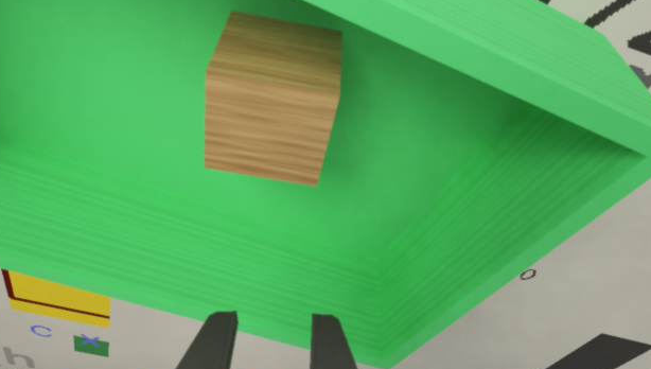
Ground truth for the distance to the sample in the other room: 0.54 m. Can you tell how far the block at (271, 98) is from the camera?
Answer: About 0.126 m.
